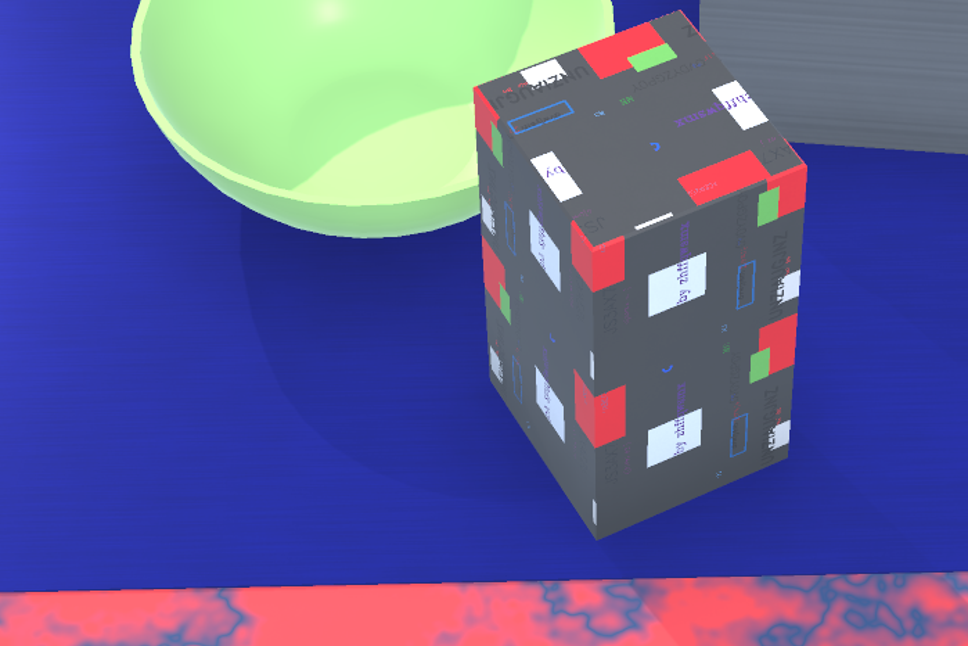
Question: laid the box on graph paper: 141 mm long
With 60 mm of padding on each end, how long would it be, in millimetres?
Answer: That comes to 261 mm.

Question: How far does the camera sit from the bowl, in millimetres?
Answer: The distance from the camera to the bowl is 944 mm.

